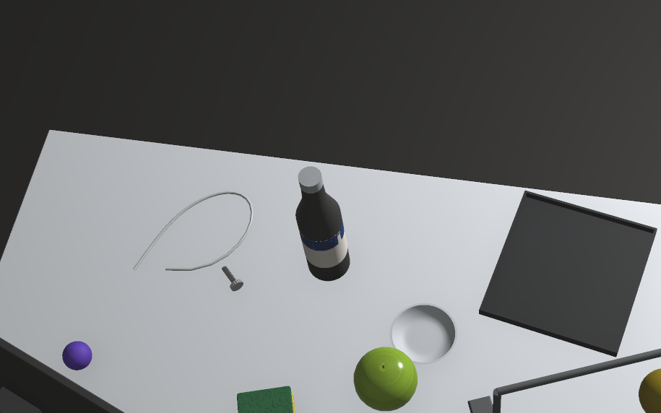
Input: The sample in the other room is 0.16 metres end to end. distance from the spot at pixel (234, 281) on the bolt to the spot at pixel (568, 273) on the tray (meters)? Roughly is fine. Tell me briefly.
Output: Close to 0.5 metres.
